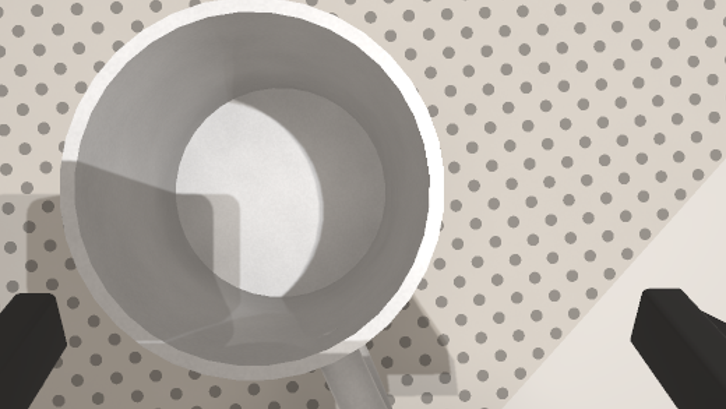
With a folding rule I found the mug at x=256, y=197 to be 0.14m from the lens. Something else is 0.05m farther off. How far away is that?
0.19m

